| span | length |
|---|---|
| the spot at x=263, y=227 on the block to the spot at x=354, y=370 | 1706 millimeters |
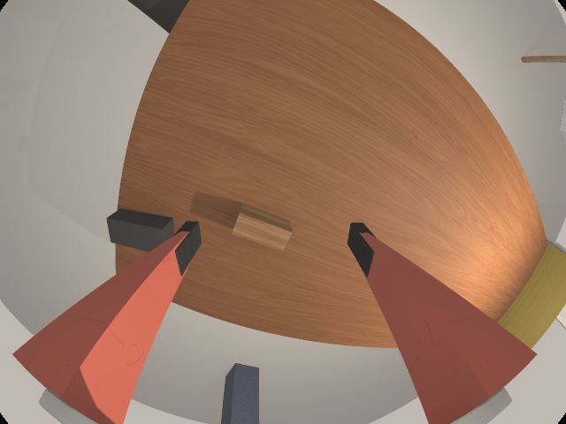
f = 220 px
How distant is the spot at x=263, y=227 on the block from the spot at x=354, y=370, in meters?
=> 1.706 metres
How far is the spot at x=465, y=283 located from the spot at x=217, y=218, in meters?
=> 0.419 metres
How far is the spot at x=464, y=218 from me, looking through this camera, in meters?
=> 0.223 metres
